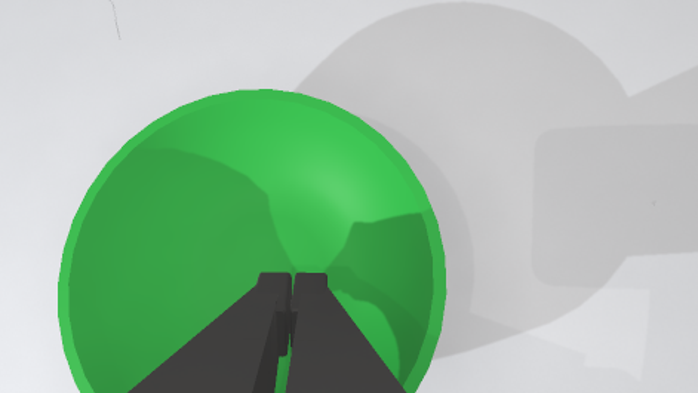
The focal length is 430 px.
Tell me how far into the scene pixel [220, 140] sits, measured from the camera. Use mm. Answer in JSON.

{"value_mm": 128}

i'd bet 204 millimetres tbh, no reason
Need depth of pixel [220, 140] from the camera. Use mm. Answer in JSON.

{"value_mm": 128}

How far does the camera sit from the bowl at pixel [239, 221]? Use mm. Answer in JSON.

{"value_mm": 134}

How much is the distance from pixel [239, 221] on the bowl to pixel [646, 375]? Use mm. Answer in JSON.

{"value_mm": 122}

